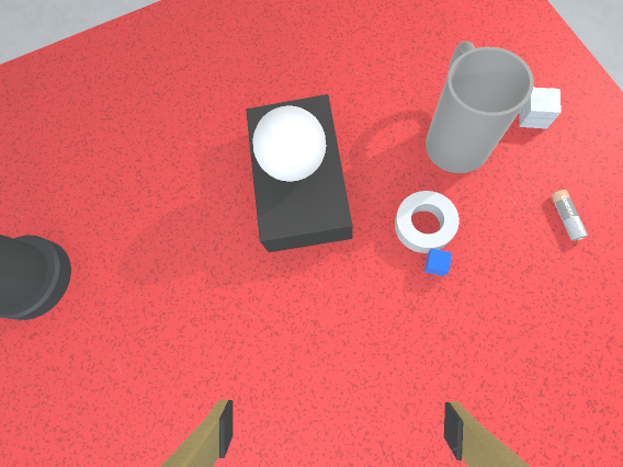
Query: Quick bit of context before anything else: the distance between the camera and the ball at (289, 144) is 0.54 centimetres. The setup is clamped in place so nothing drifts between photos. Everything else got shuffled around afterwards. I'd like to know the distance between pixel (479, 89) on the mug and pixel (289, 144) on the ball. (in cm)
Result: 20.5 centimetres
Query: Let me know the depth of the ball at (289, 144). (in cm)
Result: That 0.54 centimetres doesn't fit this picture. I'd estimate 31.5 centimetres.
